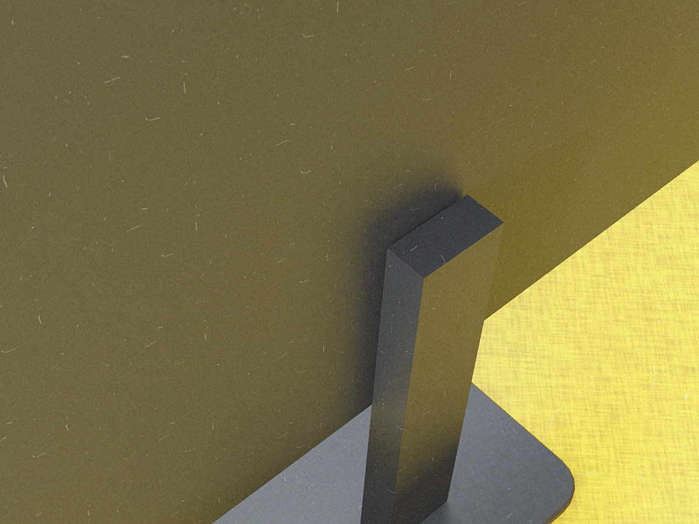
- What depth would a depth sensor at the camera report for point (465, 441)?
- around 814 millimetres
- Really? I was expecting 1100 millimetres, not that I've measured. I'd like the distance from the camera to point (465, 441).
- around 814 millimetres
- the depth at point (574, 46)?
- around 579 millimetres
